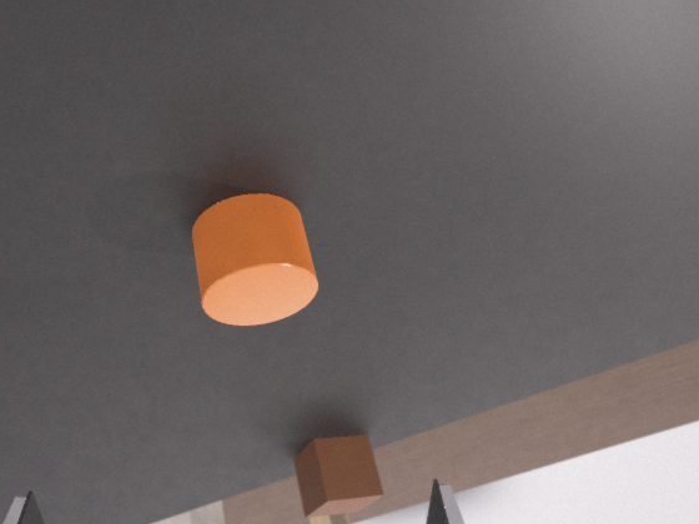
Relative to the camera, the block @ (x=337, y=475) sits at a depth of 34.3cm.
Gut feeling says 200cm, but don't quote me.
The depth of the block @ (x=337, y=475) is 34.3cm.
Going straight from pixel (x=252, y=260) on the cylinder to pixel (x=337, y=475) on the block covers 22.1cm.
